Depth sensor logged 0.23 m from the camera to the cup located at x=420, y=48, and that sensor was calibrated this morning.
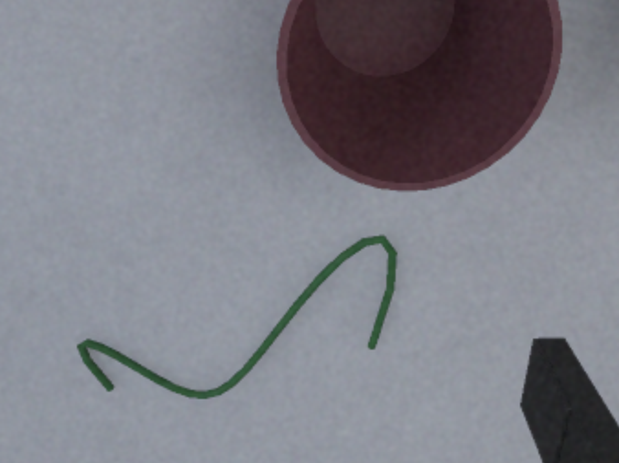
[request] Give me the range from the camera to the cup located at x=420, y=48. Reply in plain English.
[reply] Depth: 0.23 m.
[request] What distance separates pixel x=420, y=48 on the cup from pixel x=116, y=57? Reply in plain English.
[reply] I get 0.098 m.
